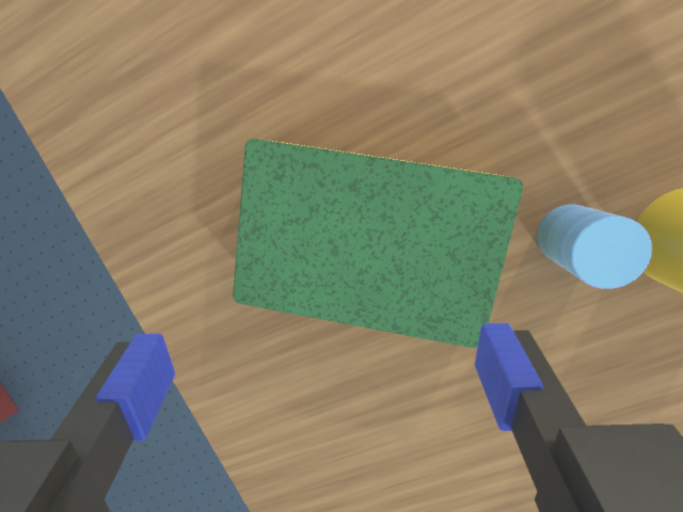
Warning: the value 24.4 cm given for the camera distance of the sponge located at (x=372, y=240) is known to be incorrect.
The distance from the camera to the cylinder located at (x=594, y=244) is 14.9 cm.
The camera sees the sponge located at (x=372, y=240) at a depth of 17 cm.
